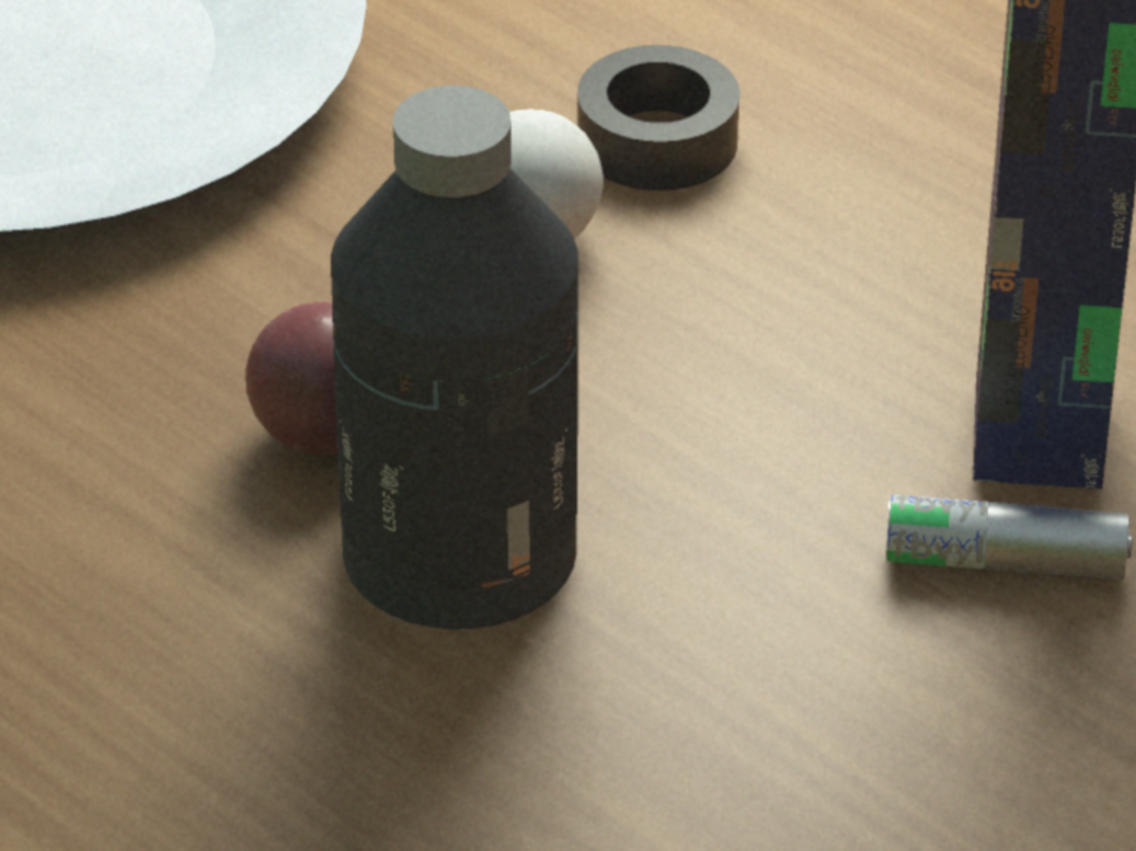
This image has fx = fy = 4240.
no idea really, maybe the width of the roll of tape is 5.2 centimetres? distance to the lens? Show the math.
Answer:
Real size ≈ 4.9 cm
Edge pixels: (578, 118), (738, 118)
Size in pixels = 738 - 578 = 160 px
Depth = focal length × real size / size in pixels = 4240 × 4.9 / 160 = 129.8 cm
